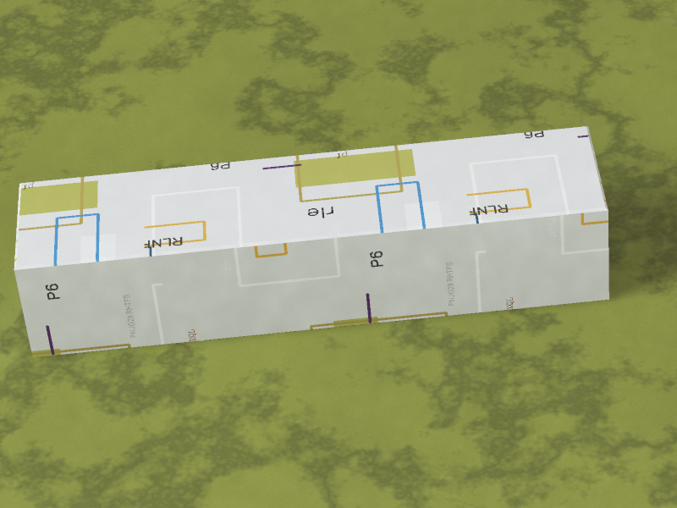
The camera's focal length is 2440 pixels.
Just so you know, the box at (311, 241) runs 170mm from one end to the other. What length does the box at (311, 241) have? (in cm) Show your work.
Actual span = 17.0 cm (your figure)
There's nothing to calculate: the length is 17.0 cm.
